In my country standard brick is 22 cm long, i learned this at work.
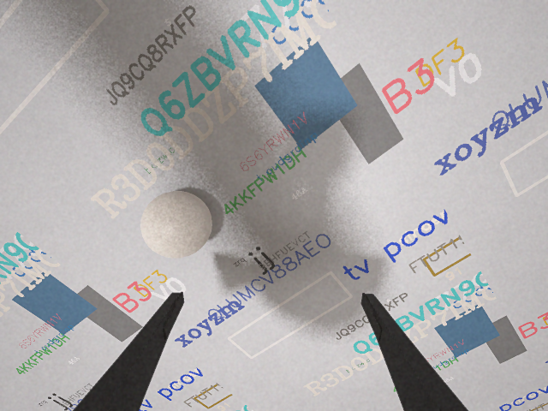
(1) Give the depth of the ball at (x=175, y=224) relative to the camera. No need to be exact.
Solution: In camera coordinates, the ball at (x=175, y=224) has a depth of 15 cm.
